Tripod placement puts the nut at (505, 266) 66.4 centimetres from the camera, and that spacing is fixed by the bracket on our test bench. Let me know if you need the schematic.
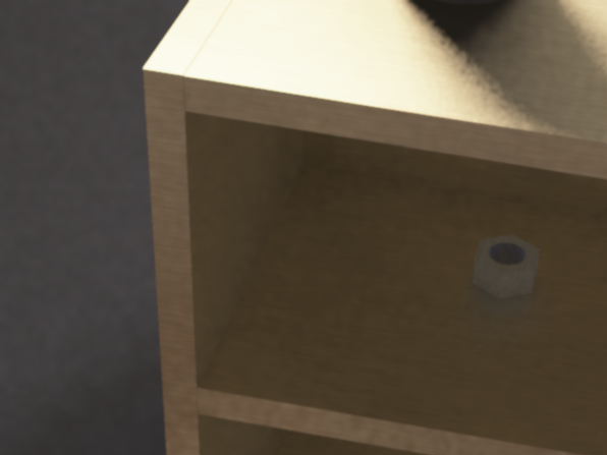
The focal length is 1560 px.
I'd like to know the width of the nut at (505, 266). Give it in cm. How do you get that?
Depth ≈ 66.4 cm (as stated)
Edge pixels: (475, 262), (536, 270)
Apparent size = √((536 - 475)² + (270 - 262)²) = 62 px
Actual size = depth · apparent size / focal length = 66.4 · 62 / 1560 = 2.6 cm
